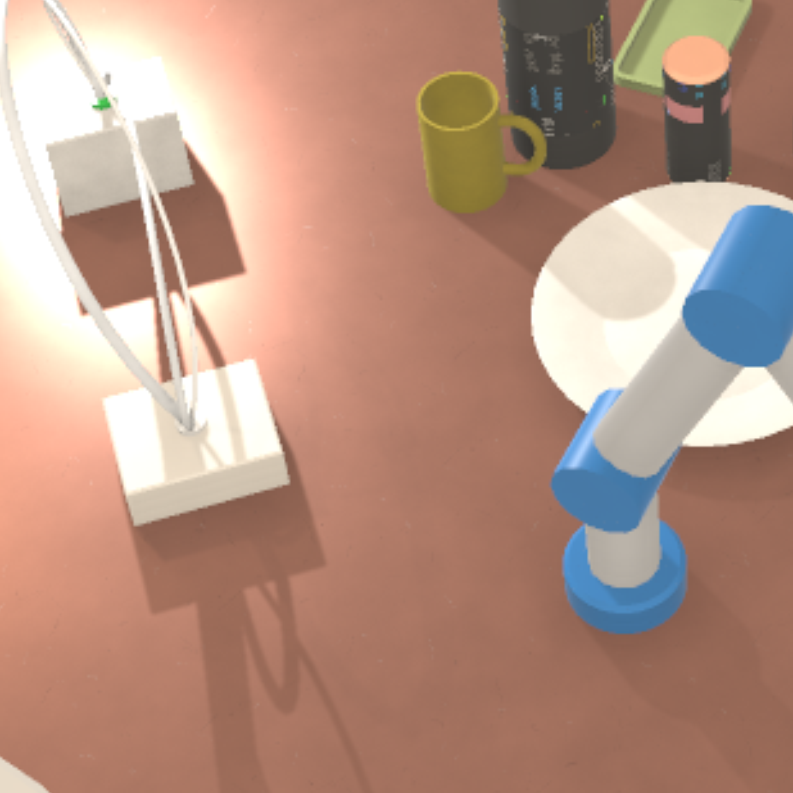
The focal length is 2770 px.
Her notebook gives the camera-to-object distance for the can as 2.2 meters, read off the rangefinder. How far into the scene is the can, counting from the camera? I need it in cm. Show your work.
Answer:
Depth = 220.0 cm (your figure)
There's nothing to calculate: the depth is 220.0 cm.
